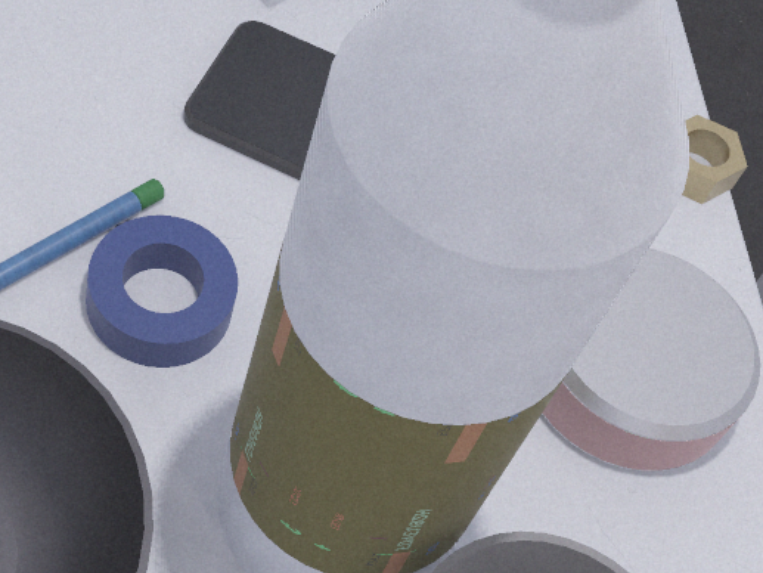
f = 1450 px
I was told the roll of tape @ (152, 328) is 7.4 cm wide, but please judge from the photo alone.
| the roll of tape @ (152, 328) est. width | 5.8 cm. |
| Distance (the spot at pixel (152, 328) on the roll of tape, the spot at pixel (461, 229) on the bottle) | 24.5 cm. |
